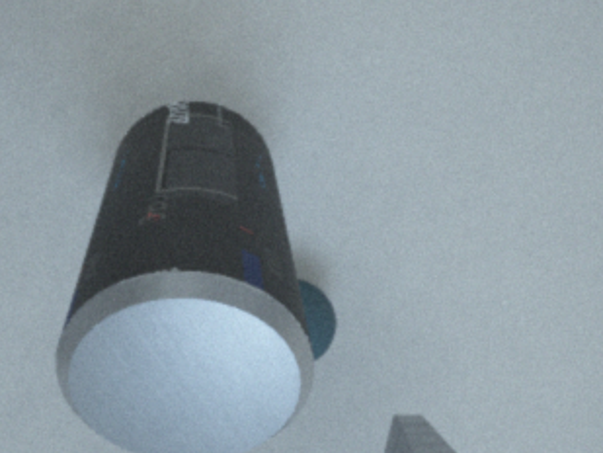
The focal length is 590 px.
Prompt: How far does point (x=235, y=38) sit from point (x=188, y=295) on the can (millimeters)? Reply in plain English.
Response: About 125 mm.

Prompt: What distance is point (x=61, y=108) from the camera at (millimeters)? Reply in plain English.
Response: Roughly 223 mm.

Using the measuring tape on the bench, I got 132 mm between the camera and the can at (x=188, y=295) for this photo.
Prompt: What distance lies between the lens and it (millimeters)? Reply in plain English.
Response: That's 132 mm.

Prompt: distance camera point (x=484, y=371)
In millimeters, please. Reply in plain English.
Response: The depth is 337 mm.

